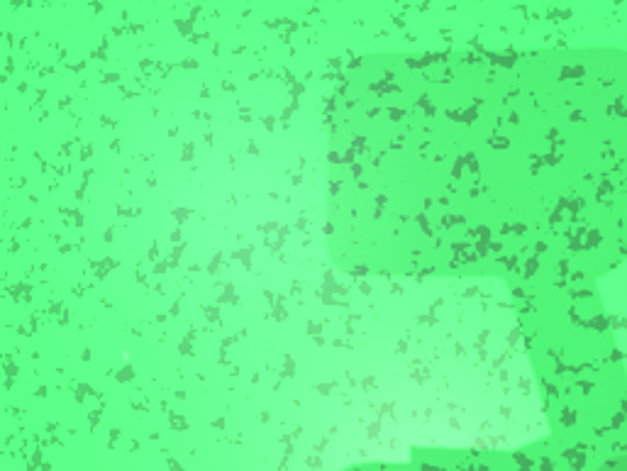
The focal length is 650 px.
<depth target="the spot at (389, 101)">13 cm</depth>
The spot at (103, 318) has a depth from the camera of 13 cm.
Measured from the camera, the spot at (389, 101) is 13 cm away.
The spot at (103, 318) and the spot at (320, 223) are 5 cm apart.
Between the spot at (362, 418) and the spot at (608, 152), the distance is 7 cm.
